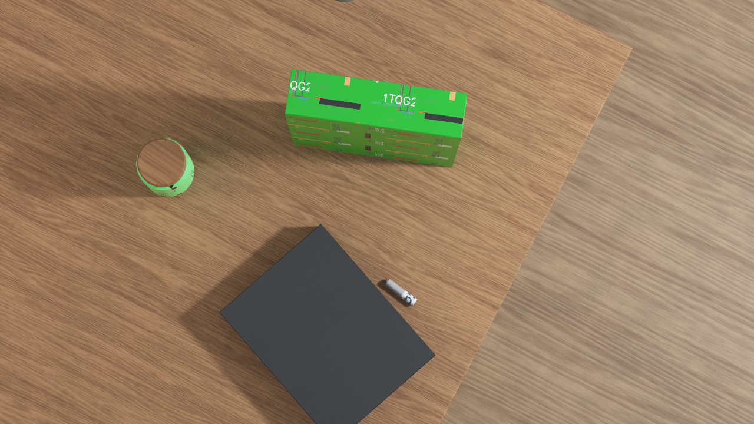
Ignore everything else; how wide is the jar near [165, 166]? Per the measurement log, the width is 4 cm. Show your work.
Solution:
Real size = 4.0 cm (from the question)
No estimate is needed, so the answer is 4.0 cm.
